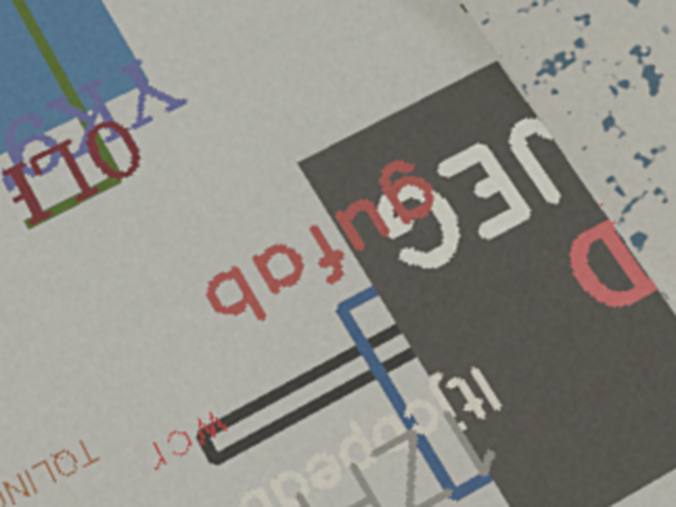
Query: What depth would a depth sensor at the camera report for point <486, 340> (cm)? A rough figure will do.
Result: Roughly 19 cm
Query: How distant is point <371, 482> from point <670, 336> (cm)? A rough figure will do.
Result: Roughly 5 cm
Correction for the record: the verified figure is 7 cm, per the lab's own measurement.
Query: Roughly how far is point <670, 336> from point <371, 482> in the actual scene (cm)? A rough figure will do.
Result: 7 cm
